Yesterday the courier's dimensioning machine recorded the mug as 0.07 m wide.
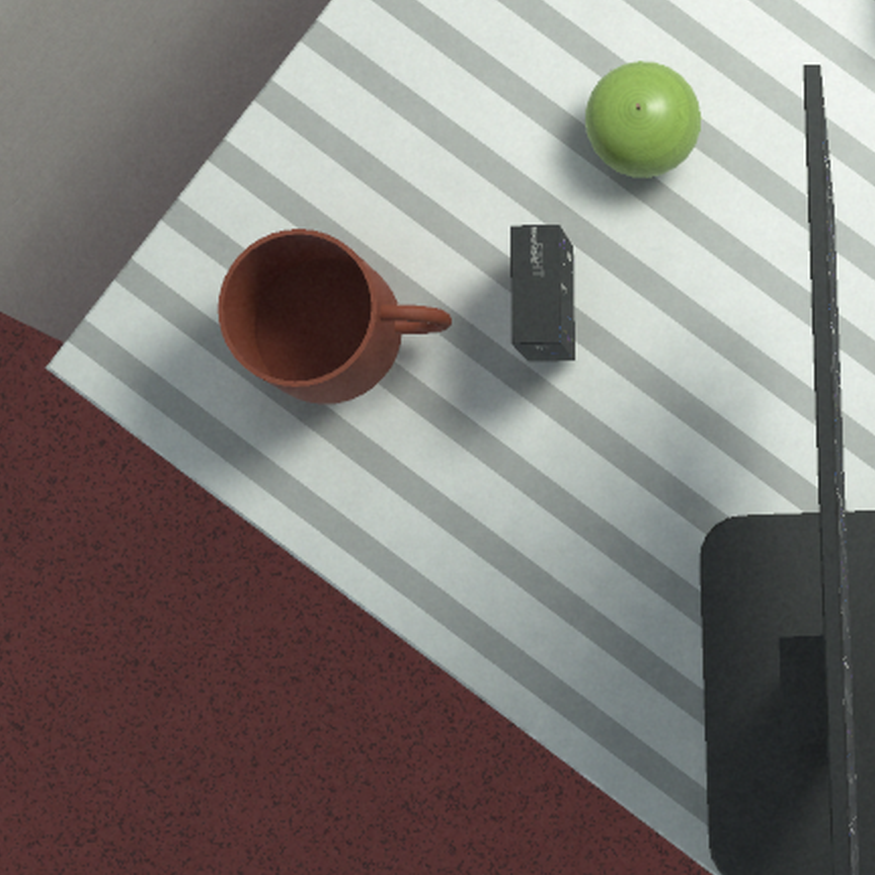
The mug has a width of 0.07 m.
